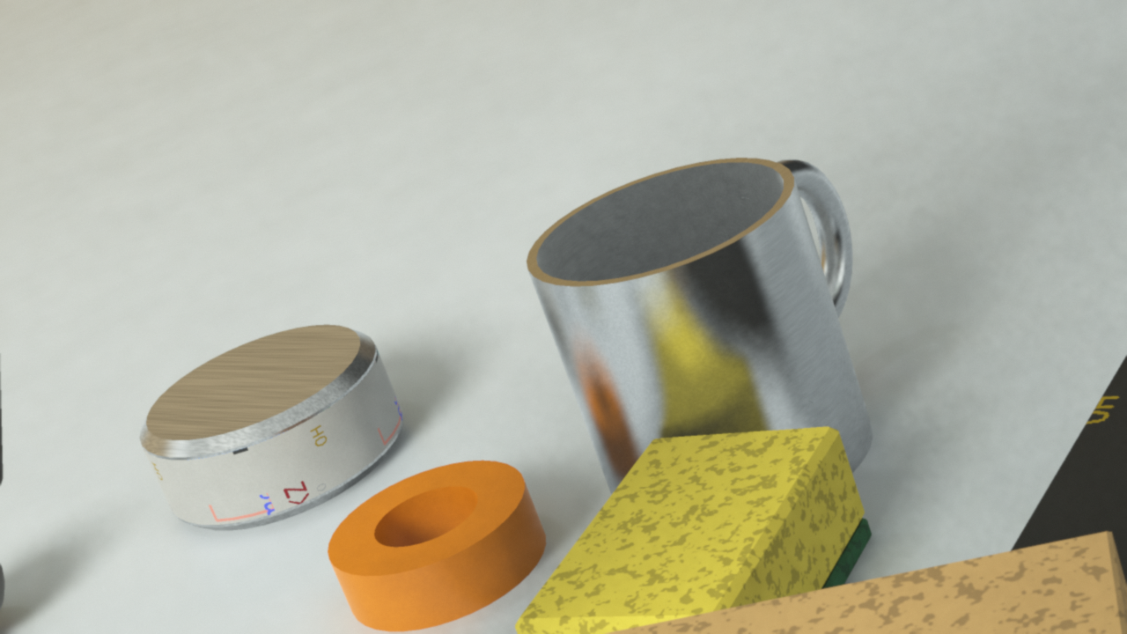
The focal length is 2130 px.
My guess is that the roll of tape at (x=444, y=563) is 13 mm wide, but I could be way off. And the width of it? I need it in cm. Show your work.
Depth ≈ 60.8 cm
Opposite edges: (341, 584), (535, 507)
Size in the image = sqrt((535 - 341)^2 + (584 - 507)^2) = 209 px
True size = depth * size in the image / focal length = 60.8 * 209 / 2130 = 6.0 cm
